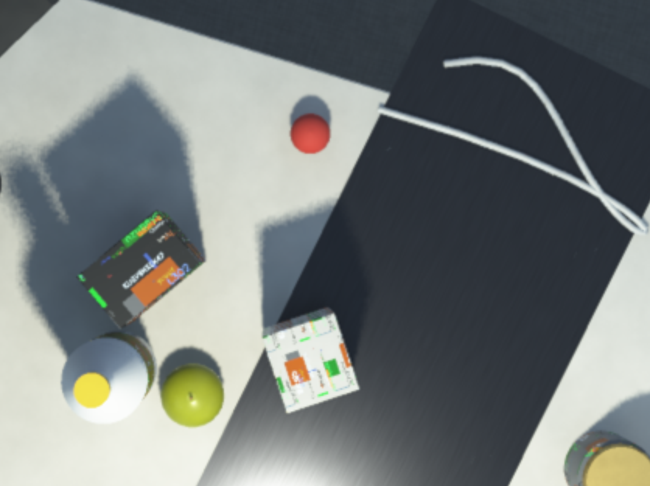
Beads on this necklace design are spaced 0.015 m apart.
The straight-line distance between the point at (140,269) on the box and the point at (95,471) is 0.3 m.
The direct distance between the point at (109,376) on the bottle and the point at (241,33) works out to 1 m.
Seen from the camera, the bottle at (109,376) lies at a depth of 1.7 m.
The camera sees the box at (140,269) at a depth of 1.8 m.
